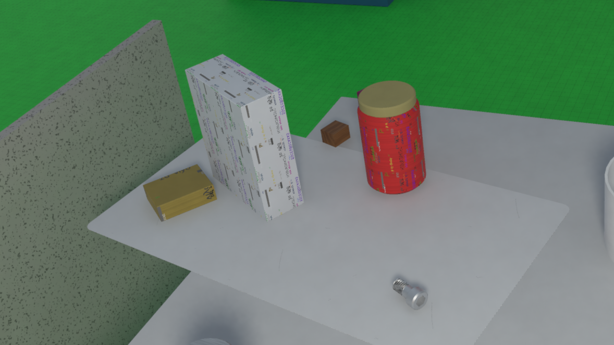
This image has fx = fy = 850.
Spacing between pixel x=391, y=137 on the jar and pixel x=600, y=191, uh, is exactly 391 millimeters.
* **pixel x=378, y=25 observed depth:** 5075 millimeters
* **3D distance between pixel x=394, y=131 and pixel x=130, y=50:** 802 millimeters
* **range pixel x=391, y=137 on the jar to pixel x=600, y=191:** 391 millimeters
